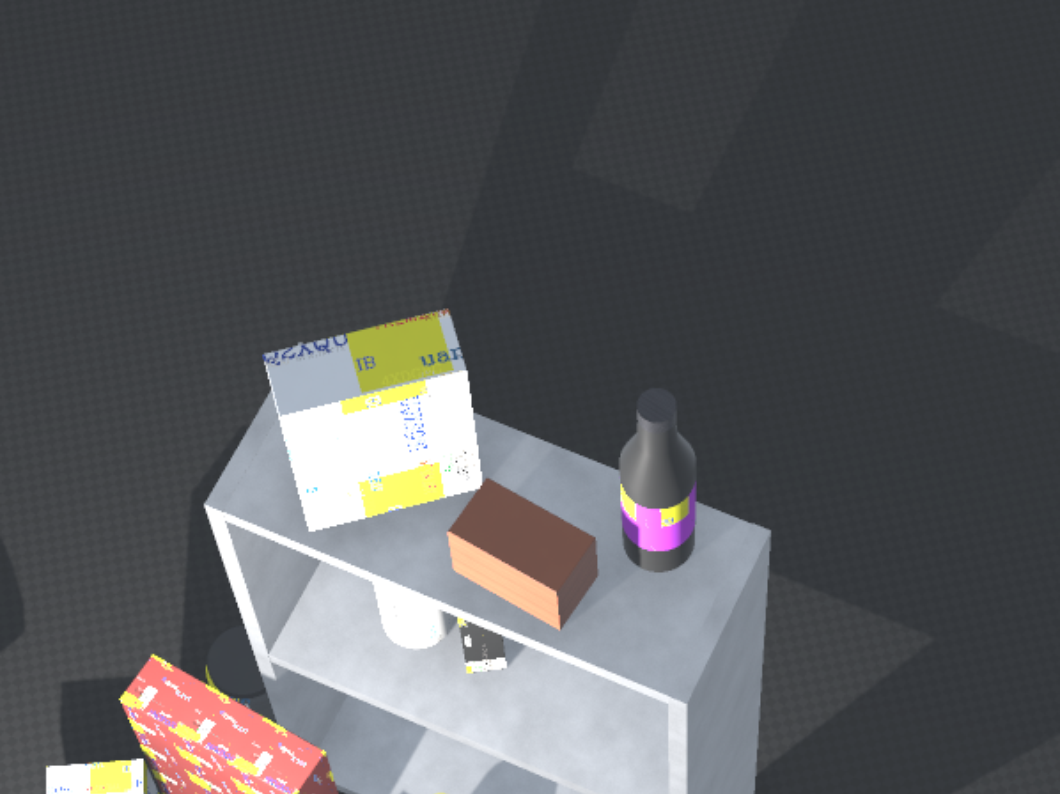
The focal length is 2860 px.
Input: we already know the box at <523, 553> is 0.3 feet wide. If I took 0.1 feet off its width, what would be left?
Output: Going by the figure you gave, it's 0.2 feet.
